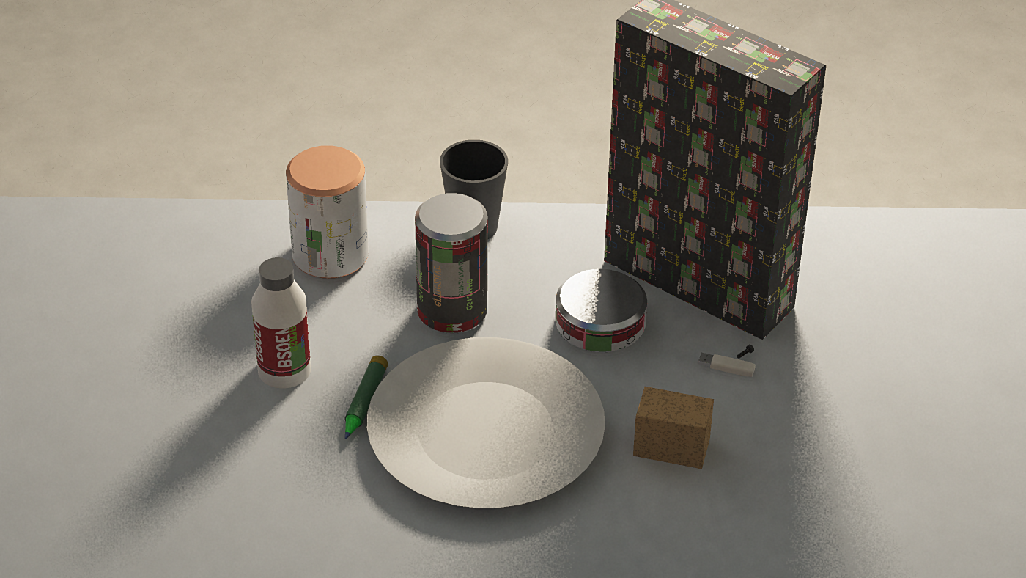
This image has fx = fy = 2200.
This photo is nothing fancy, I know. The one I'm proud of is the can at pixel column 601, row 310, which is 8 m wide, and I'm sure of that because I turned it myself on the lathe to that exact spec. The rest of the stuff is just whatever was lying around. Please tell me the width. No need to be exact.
It looks closer to 8 centimetres, so I'd double-check that 8 m.
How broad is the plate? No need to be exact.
21 centimetres
